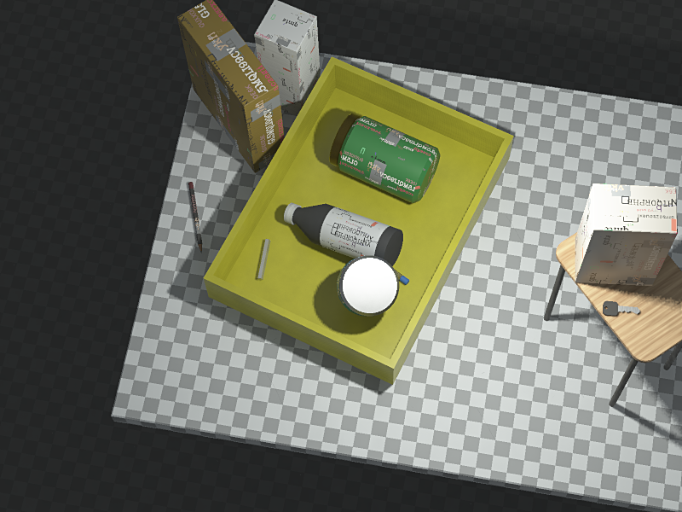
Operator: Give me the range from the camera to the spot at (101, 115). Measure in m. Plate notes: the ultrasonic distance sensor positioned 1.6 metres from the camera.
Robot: About 3.06 metres
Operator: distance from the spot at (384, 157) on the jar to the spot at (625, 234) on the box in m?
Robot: About 0.49 metres
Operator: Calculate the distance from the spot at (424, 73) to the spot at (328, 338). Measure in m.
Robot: About 0.49 metres
